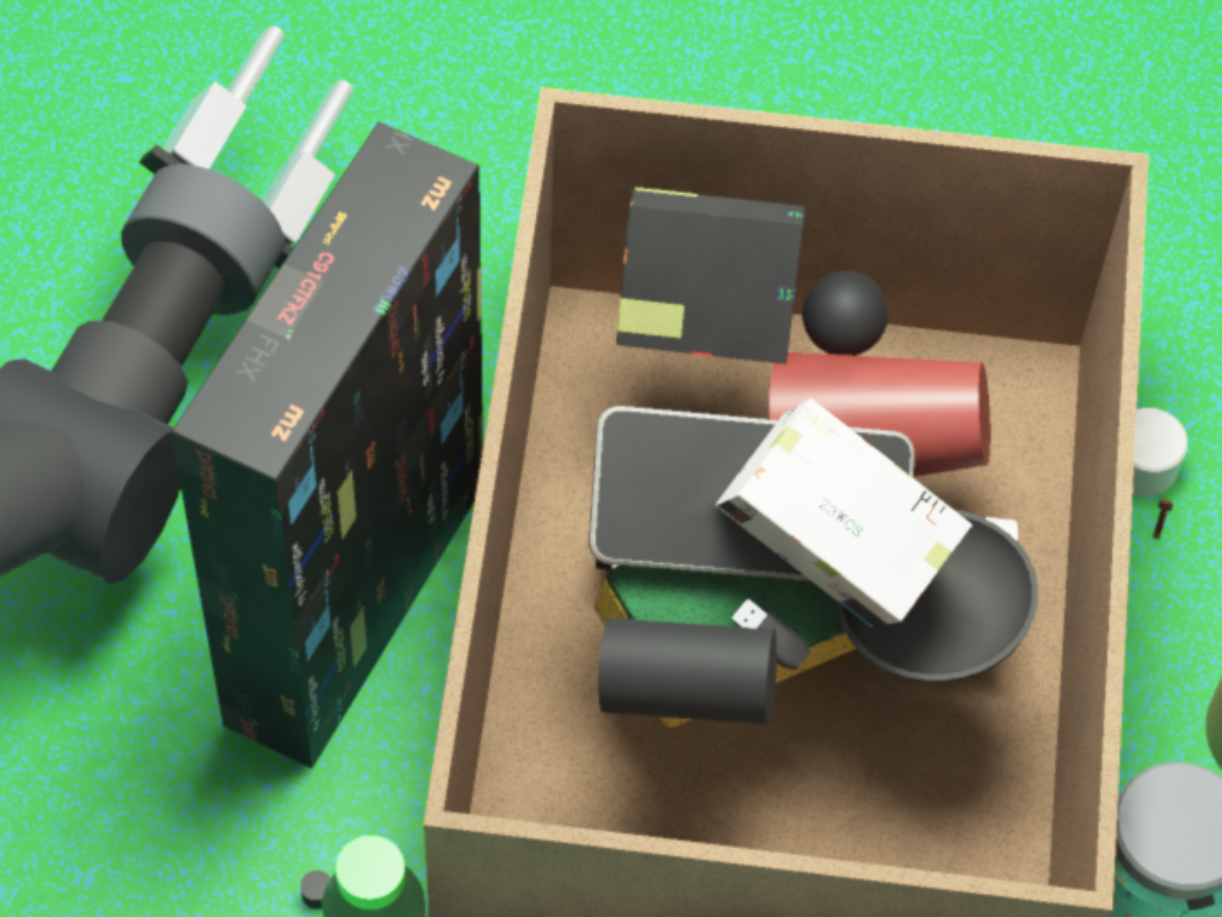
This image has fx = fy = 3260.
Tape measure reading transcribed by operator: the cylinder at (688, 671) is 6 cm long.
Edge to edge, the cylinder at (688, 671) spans 3 cm.
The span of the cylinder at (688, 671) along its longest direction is 6 cm.
